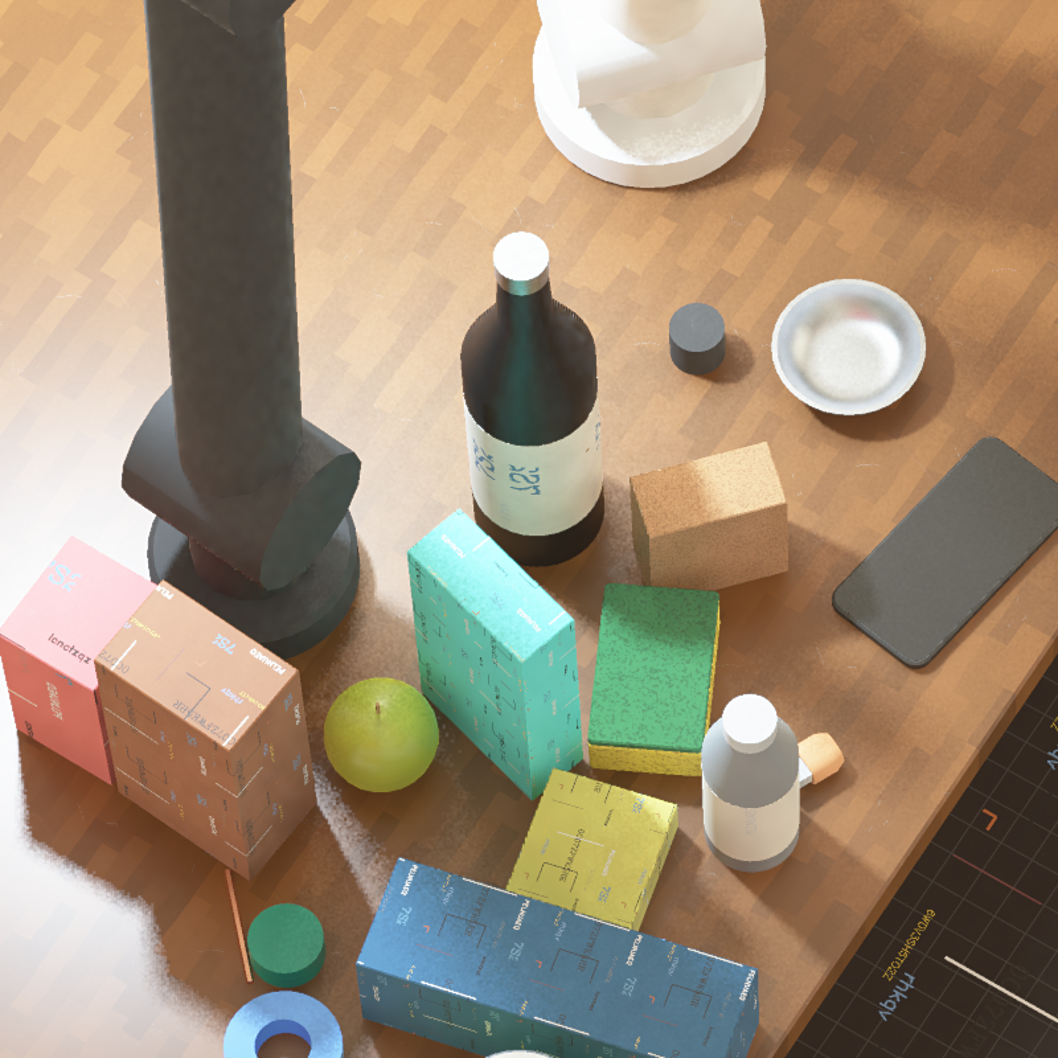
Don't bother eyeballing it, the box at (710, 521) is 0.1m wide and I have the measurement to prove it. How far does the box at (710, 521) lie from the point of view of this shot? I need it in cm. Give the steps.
Real span: about 10.0 cm (from the question)
Opposite edges: (632, 543), (786, 504)
Apparent span = sqrt((786 - 632)^2 + (543 - 504)^2) = 159 px
Focal length: about 7680 px
Depth = focal length * real span / apparent span = 7680 * 10.0 / 159 = 483.0 cm
